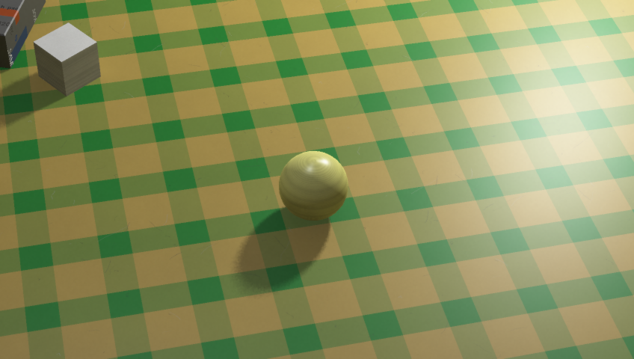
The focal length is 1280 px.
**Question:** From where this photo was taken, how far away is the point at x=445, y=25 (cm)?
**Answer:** I'd say 87.9 cm.

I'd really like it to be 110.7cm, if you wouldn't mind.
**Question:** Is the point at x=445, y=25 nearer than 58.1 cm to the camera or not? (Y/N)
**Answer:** N

